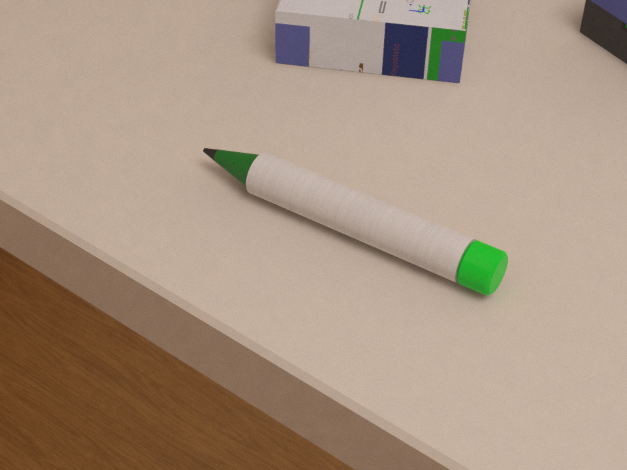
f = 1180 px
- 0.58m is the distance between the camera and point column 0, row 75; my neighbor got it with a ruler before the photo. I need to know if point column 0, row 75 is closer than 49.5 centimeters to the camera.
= No.
